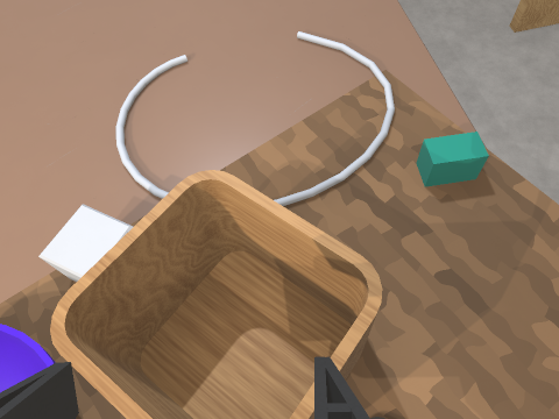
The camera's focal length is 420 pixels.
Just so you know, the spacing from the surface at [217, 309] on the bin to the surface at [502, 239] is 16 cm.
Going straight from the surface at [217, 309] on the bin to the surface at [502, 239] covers 16 cm.
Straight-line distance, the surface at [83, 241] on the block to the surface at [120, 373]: 7.7 cm.
